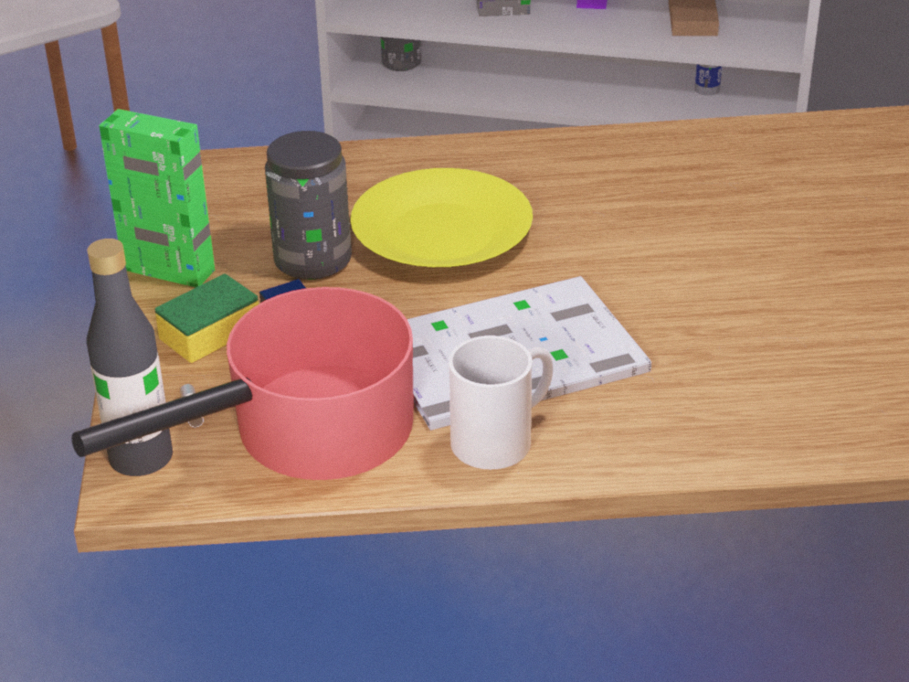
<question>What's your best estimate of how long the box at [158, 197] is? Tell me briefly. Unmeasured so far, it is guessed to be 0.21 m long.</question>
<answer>About 0.18 m, I think.</answer>
